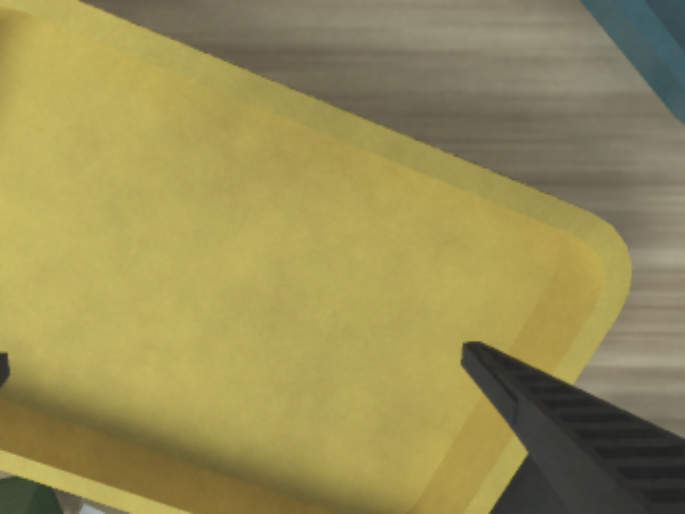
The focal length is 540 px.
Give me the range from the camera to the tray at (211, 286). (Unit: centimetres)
17.4 centimetres.
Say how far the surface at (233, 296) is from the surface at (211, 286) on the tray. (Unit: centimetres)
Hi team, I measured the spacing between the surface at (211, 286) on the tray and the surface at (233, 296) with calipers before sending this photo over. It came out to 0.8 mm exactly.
0.8 mm can't be right. It looks like about 0.8 centimetres.
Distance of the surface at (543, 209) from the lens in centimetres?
16.2 centimetres.
